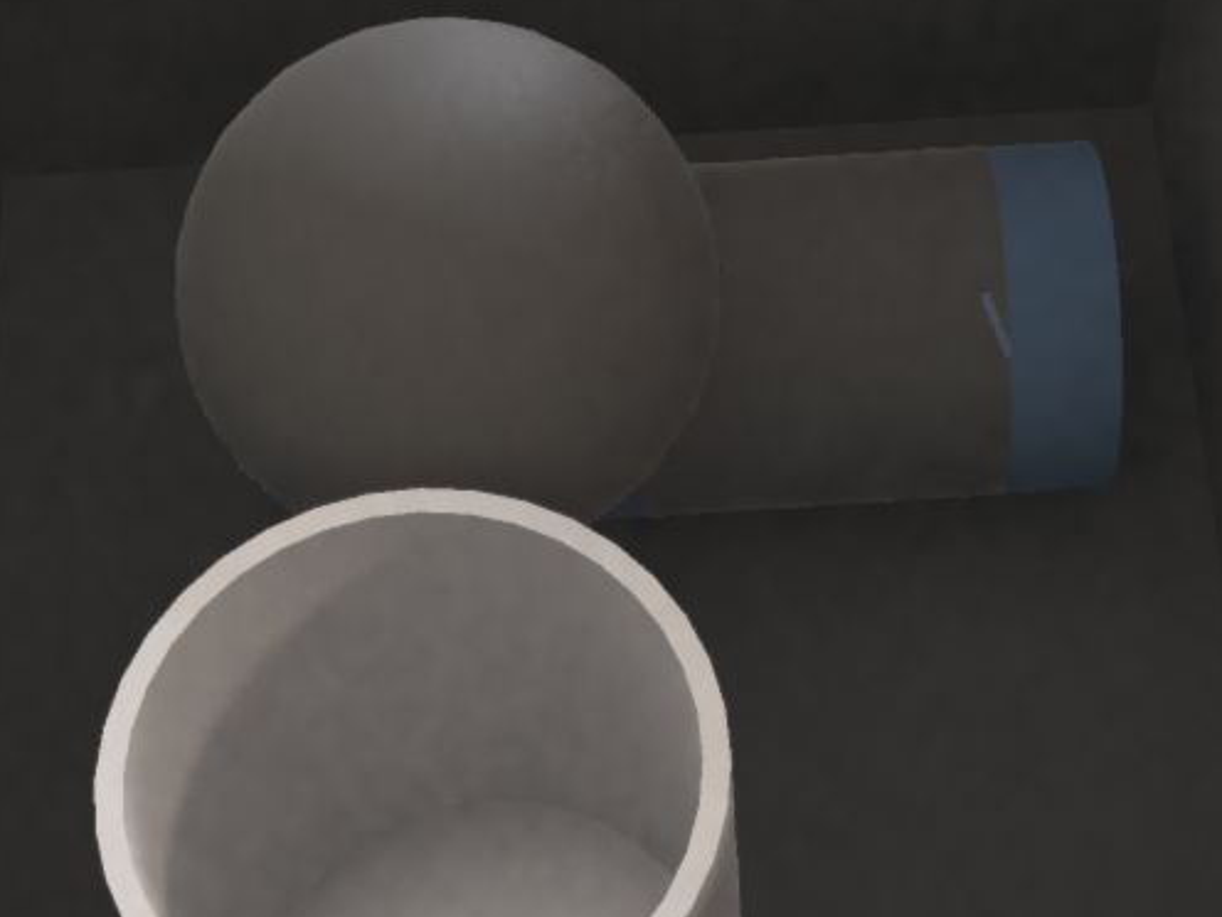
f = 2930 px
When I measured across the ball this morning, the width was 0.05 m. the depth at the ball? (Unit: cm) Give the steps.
Real size ≈ 5.0 cm (as stated)
Endpoints: (178, 260), (720, 279)
Apparent size = √((720 − 178)² + (279 − 260)²) = 542 px
Distance = focal length × real size / apparent size = 2930 × 5.0 / 542 = 27.0 cm
